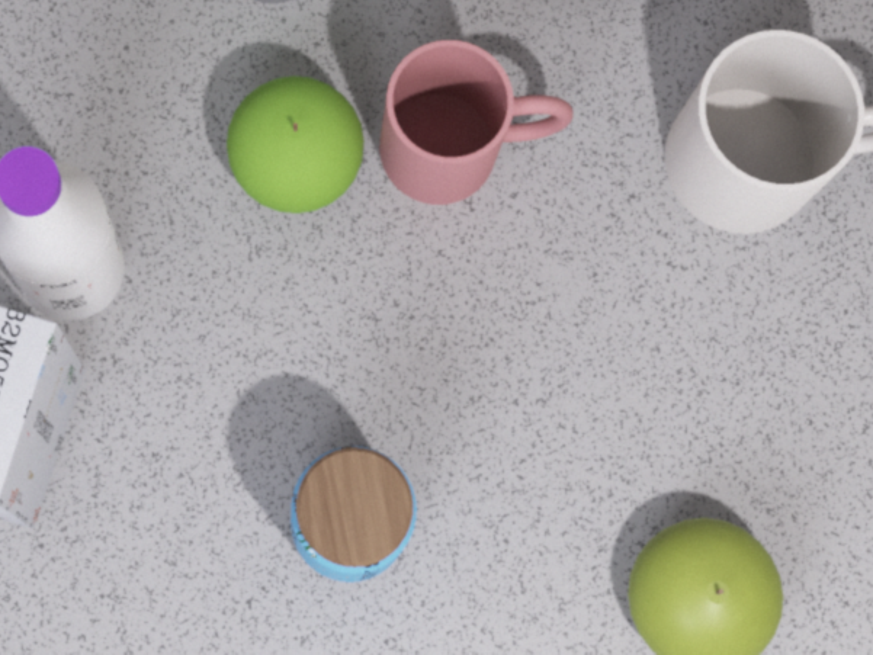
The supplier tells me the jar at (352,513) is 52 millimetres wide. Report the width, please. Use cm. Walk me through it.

Physical size ≈ 5.2 cm (as stated)
So the width is 5.2 cm.
